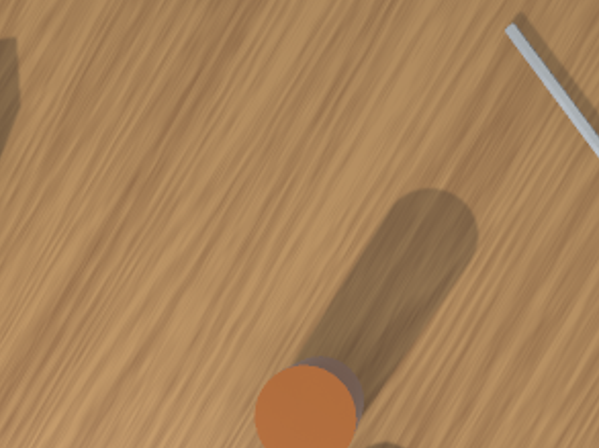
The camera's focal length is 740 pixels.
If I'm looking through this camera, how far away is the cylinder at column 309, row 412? Looks like 25 centimeters.
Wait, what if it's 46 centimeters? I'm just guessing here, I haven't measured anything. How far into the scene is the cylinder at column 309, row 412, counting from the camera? About 25 centimeters.
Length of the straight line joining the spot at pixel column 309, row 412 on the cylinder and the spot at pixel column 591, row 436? They're about 12 centimeters apart.
